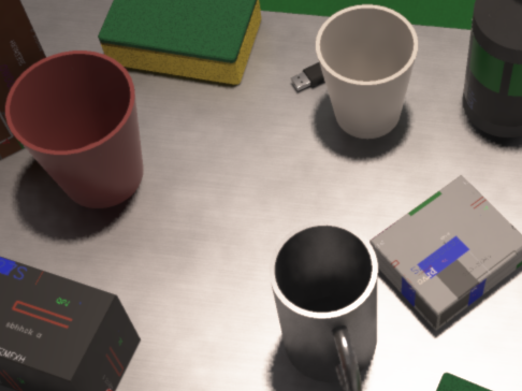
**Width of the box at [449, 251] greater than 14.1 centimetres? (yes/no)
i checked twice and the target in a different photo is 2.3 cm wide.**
No

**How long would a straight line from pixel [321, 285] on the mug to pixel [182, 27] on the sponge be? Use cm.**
The 3D distance between pixel [321, 285] on the mug and pixel [182, 27] on the sponge comes to 25.2 centimetres.

